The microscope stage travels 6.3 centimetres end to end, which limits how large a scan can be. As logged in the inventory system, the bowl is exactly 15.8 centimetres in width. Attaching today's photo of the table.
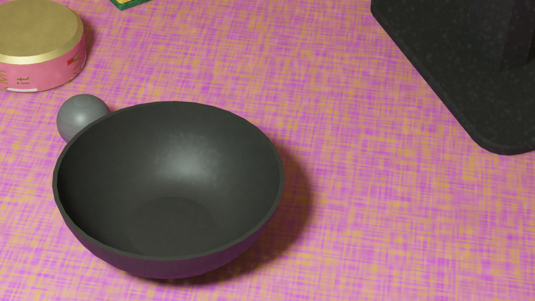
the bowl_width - 15.8 centimetres
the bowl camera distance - 81.6 centimetres
